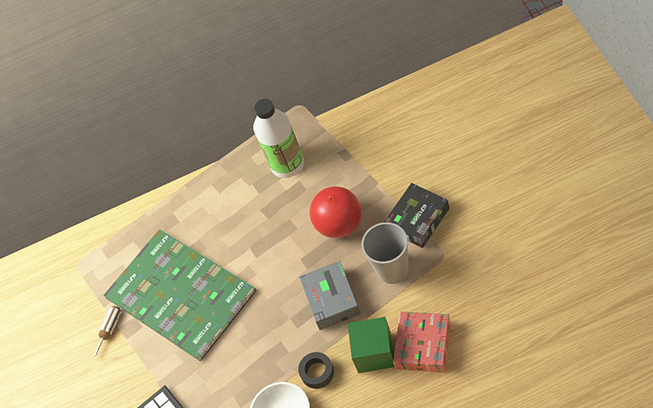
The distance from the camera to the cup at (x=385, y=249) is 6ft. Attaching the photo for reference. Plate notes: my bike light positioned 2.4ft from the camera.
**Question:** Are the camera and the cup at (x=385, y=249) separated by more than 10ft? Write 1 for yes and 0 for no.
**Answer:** 0

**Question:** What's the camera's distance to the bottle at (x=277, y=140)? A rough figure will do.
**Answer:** ~6ft

